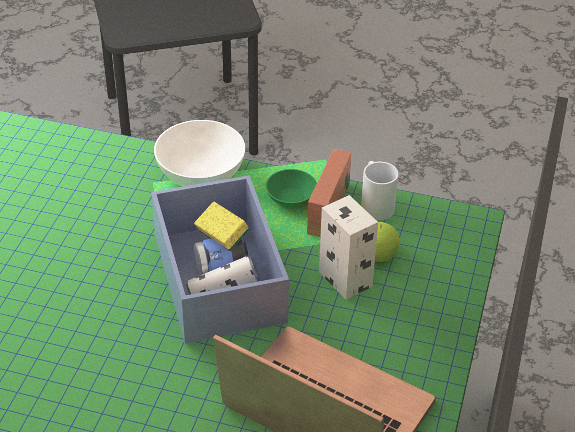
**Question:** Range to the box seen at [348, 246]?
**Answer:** 2.14 metres

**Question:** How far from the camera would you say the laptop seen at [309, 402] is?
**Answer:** 1.86 metres

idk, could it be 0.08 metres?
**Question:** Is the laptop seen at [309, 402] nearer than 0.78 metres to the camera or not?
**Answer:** No

